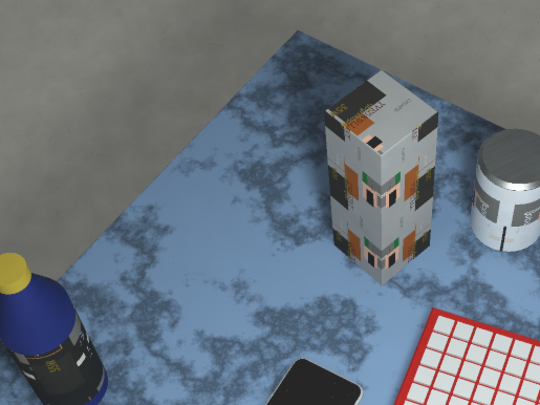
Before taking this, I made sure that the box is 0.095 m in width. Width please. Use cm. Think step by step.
Actual size ≈ 9.5 cm (from the question)
No estimate is needed, so the answer is 9.5 cm.
